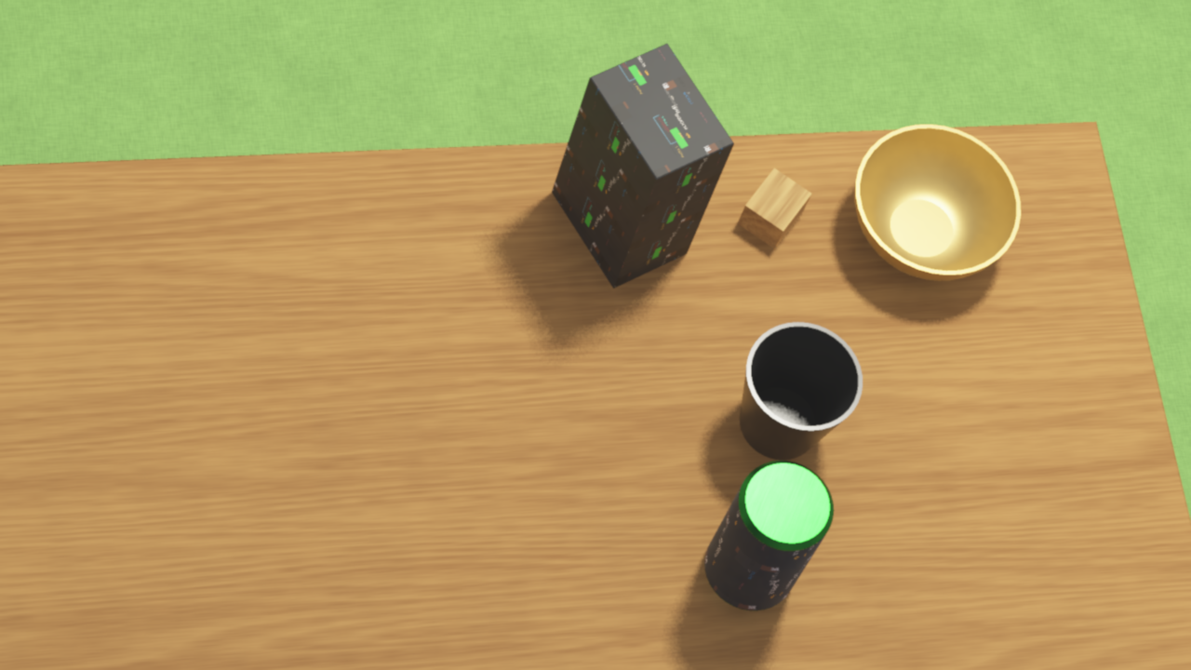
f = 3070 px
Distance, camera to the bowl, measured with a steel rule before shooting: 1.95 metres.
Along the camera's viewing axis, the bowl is 1.95 metres out.
